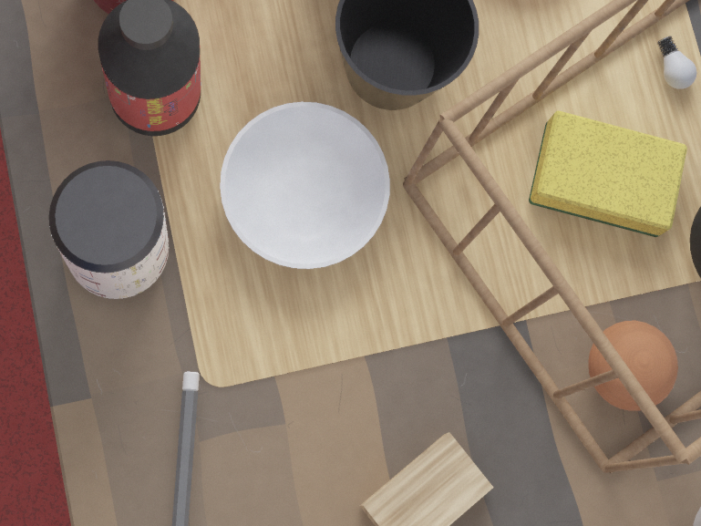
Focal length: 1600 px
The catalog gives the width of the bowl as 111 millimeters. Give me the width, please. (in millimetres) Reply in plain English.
111 millimeters wide.
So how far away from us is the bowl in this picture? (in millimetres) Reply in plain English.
1086 millimeters.
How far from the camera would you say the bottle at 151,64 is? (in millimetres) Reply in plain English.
The depth is 960 millimeters.
